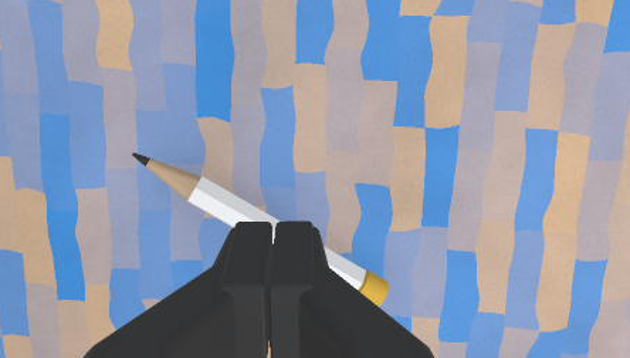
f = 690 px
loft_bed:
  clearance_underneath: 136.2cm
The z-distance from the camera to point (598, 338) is 24cm.
